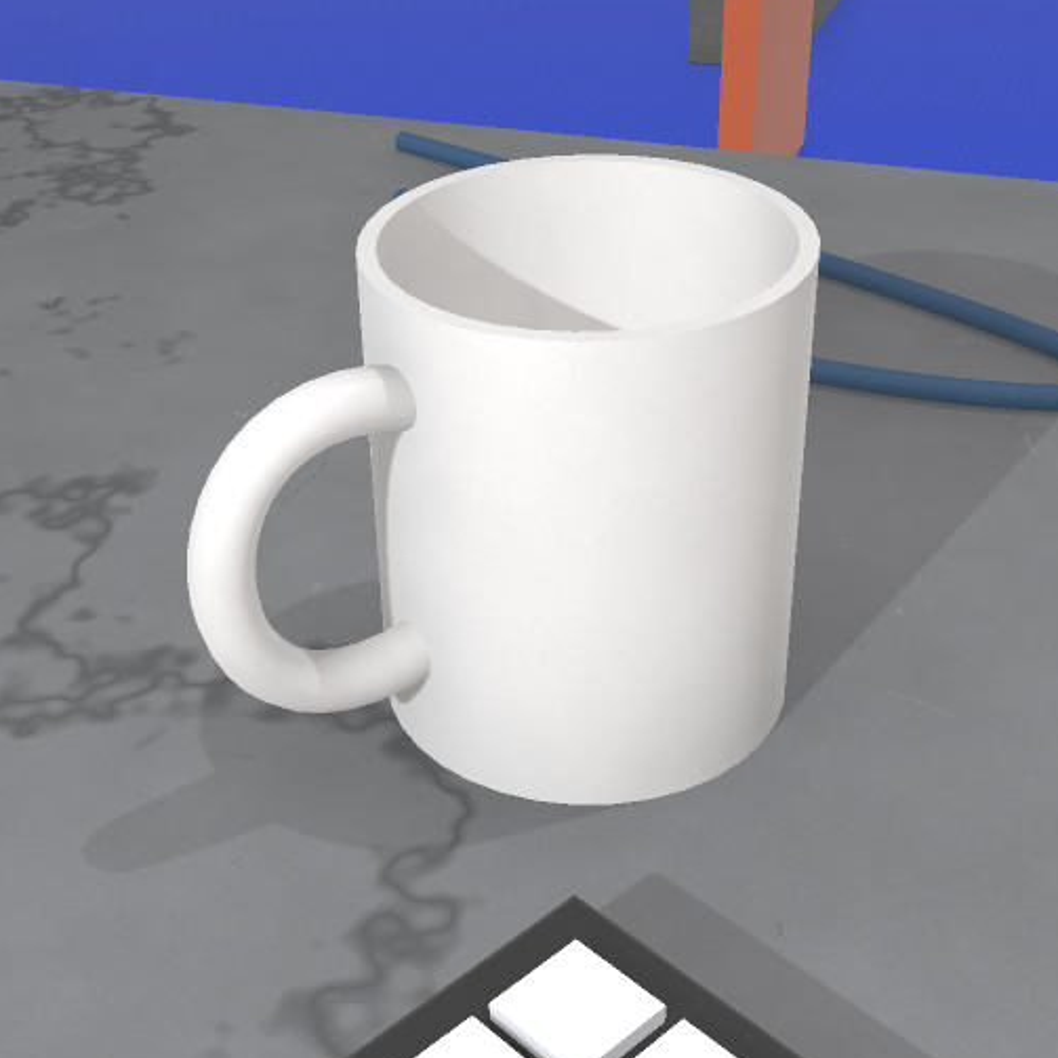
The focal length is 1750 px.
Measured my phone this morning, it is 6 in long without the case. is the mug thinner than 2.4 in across no
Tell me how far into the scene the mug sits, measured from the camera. ~9.8 in
